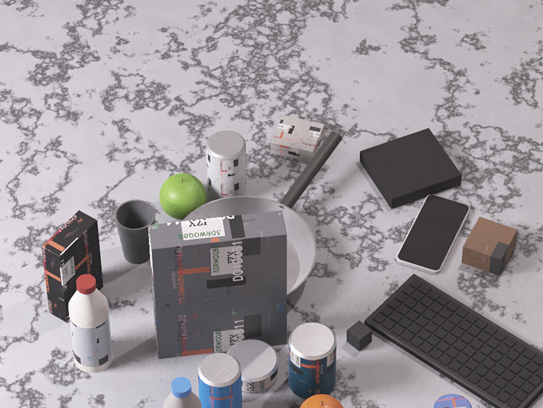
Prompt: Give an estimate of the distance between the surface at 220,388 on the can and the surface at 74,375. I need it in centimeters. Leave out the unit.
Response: 29

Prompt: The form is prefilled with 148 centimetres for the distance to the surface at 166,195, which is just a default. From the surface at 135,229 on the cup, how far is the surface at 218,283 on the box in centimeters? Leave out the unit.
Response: 24

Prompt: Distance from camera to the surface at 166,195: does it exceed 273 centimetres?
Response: Yes

